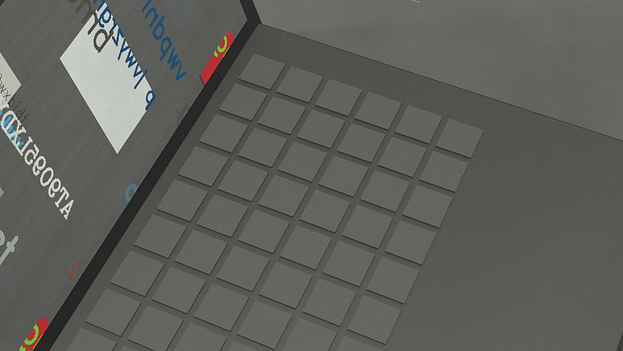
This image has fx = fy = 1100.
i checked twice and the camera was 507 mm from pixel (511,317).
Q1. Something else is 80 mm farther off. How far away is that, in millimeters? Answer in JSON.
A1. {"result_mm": 587}

